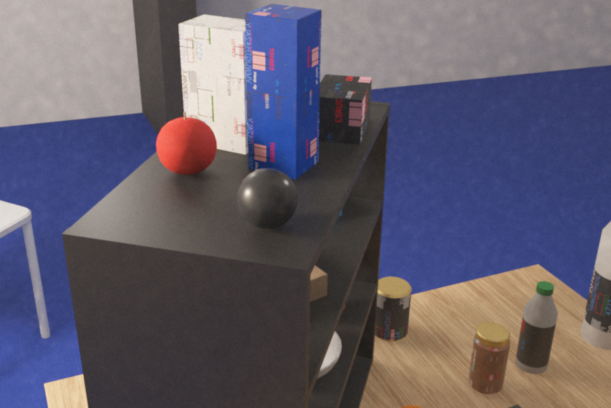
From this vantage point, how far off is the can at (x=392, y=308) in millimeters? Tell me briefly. Estimated at 1467 mm.
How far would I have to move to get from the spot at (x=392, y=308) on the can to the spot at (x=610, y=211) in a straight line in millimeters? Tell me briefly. Roughly 2237 mm in a straight line.
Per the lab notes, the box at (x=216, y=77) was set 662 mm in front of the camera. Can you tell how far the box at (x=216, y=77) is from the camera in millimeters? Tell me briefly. It's 662 mm.
